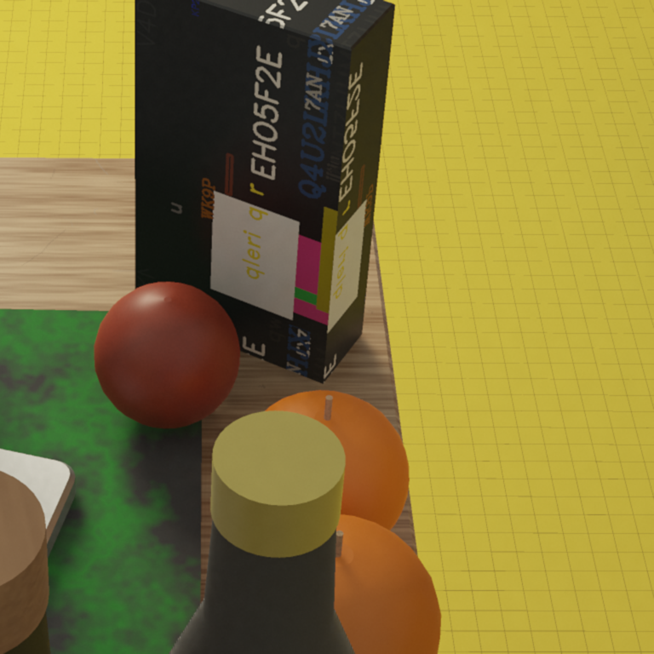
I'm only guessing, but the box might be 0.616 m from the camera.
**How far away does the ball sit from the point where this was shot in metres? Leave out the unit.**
0.734

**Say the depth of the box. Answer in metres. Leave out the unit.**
0.744

